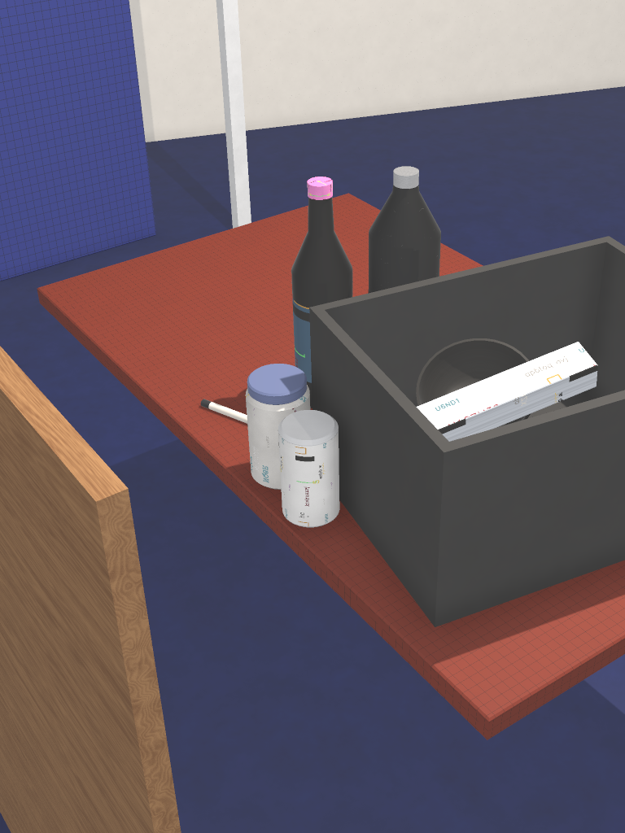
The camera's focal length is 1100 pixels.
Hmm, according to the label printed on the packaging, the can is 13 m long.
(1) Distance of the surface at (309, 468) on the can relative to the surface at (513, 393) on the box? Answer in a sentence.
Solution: The distance is about 23.1 centimeters.
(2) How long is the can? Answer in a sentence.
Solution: About 13.2 centimeters, going by the photo. Is 13 m a typo?
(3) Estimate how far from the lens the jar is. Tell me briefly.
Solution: Somewhere near 123.9 centimeters.
